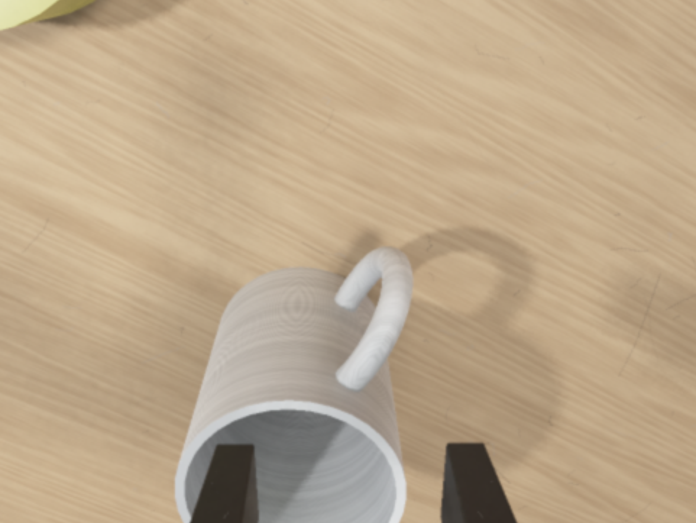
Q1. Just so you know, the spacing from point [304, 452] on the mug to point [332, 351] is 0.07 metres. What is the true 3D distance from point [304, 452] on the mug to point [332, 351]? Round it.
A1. 0.07 metres

